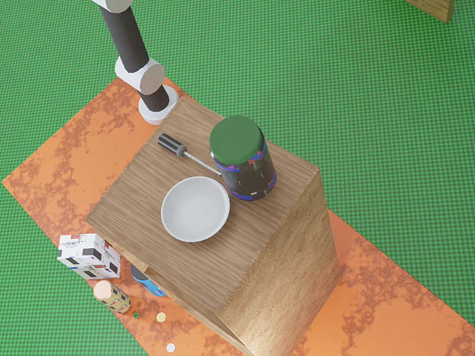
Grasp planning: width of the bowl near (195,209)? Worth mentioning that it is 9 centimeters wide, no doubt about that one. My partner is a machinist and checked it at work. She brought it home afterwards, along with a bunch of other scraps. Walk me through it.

Actual size = 9.0 cm, as given
No estimate is needed, so the answer is 9.0 cm.
